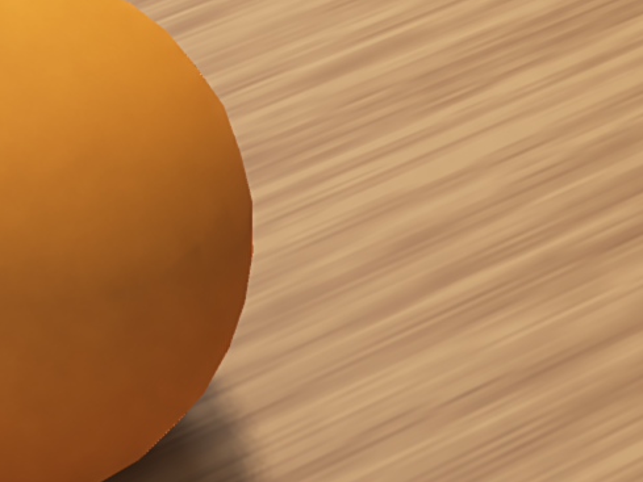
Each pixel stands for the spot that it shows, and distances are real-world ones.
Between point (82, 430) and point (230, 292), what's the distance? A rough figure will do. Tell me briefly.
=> Straight line: 3 cm.
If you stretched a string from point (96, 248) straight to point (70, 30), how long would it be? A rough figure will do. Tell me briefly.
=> About 3 cm apart.
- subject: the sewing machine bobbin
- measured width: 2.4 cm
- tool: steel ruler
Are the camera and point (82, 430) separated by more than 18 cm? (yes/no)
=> yes
